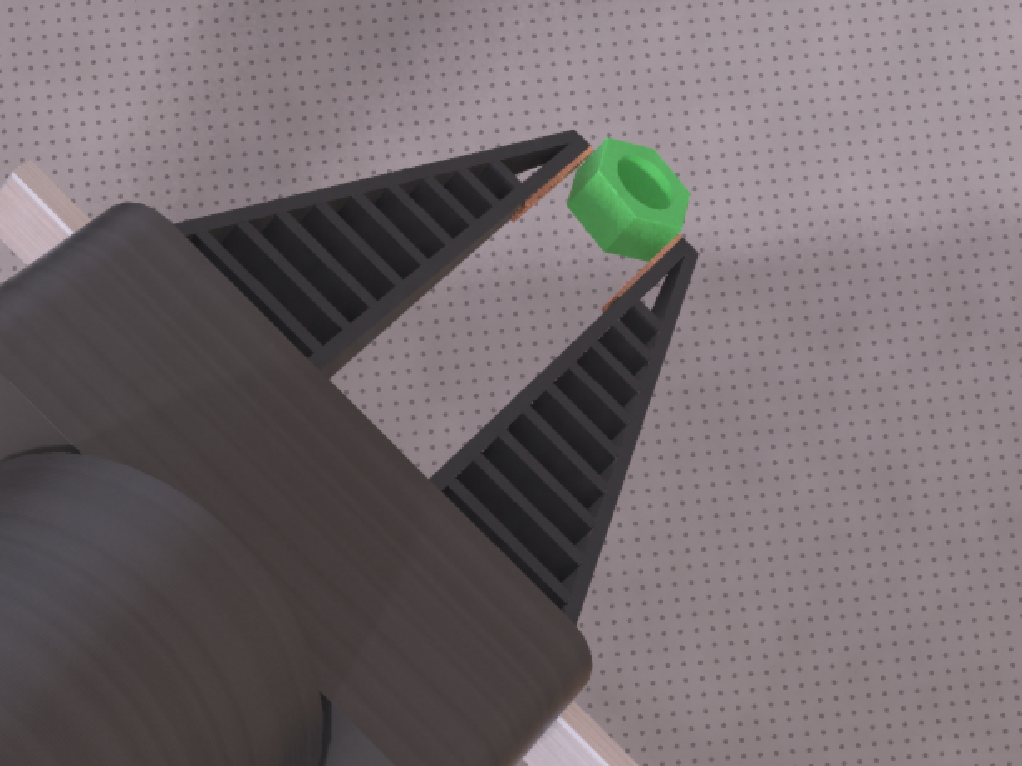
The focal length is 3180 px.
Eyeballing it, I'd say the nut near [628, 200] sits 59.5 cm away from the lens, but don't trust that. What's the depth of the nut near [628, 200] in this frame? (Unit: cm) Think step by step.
True size ≈ 2.1 cm
Endpoints: (587, 159), (668, 240)
Size in pixels = √((668 − 587)² + (240 − 159)²) = 115 px
Distance from the camera = focal length × true size / size in pixels = 3180 × 2.1 / 115 = 58.1 cm
